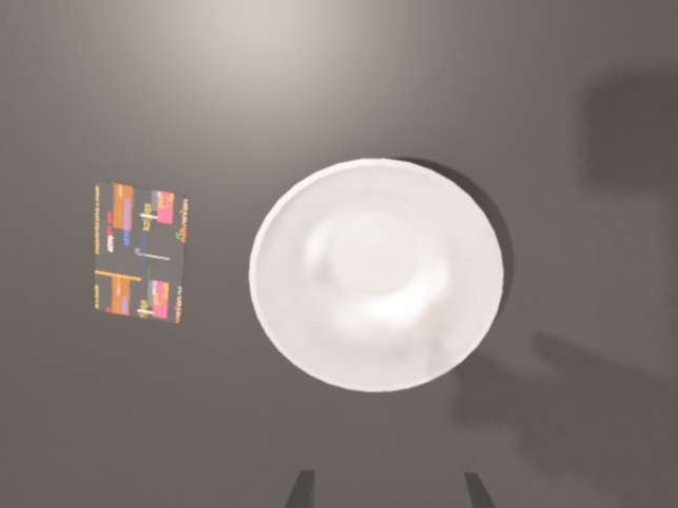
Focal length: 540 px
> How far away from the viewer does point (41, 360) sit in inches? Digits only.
15
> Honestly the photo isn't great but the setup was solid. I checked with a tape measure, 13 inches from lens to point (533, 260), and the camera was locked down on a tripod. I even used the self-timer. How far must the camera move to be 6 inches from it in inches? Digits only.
7
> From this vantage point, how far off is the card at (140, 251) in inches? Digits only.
14
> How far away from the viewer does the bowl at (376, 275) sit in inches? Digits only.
13
